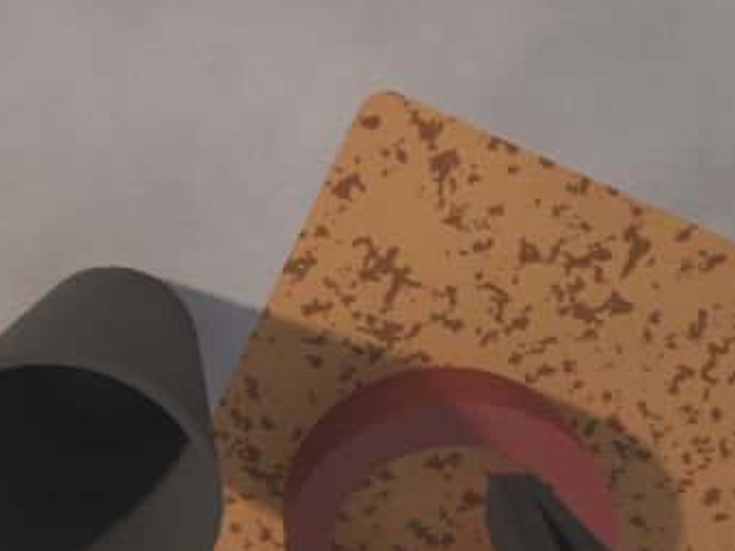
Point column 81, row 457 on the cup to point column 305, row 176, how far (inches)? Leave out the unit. 4.3
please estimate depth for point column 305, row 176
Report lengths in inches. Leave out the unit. 10.4
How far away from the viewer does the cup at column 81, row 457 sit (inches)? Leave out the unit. 10.3
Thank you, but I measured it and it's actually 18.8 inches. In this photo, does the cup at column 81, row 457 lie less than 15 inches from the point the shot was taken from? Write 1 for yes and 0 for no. 0
